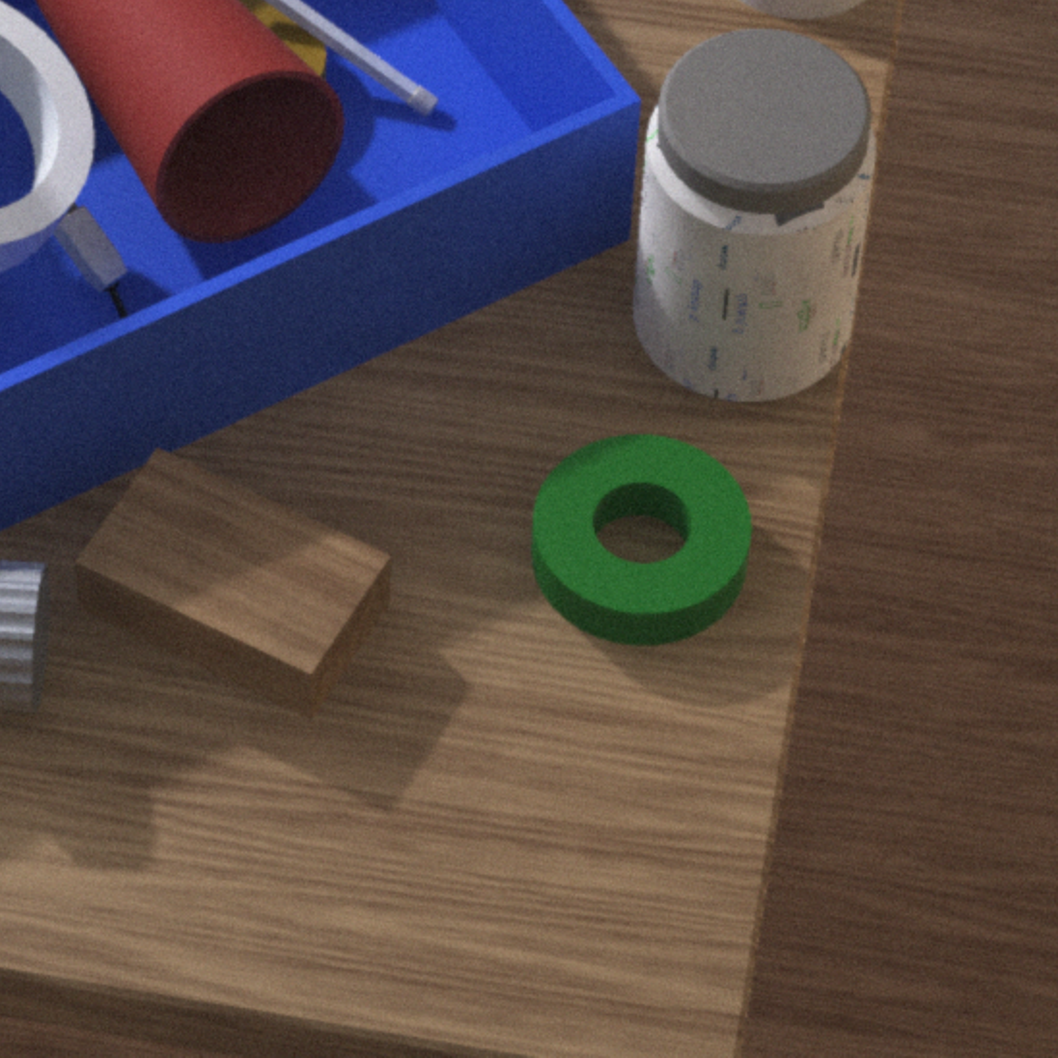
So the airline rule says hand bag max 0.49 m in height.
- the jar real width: 0.07 m.
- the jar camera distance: 1.54 m.
